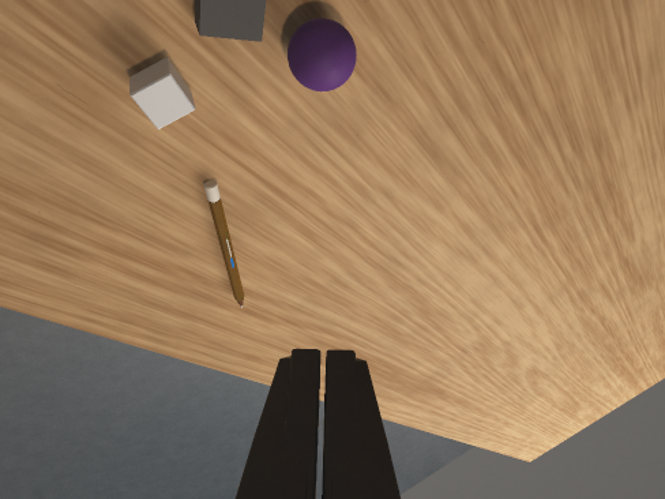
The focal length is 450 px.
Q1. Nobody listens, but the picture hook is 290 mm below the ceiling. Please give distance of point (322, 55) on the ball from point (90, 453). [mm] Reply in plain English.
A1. I get 2539 mm.

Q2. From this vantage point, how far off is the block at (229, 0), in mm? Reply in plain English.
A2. Roughly 231 mm.

